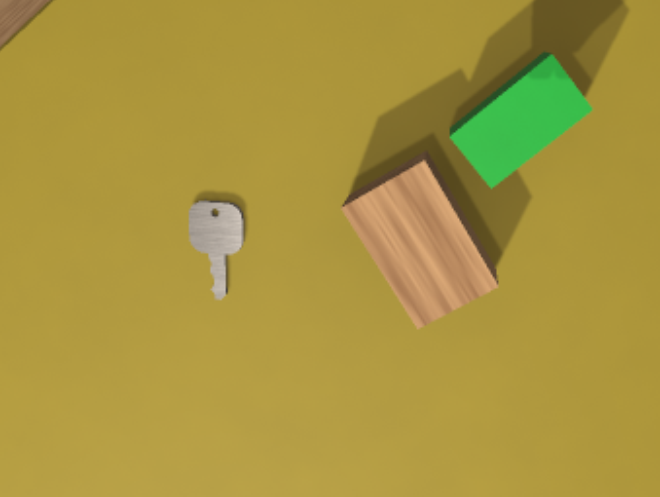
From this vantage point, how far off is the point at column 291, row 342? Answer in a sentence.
It's roughly 35.8cm from the lens.
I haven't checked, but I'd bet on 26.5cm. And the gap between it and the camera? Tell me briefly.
Estimated at 35.8cm.
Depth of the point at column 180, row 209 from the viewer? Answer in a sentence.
The depth is 34.6cm.
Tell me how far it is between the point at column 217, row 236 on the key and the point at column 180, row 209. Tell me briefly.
Estimated: 2.2cm.
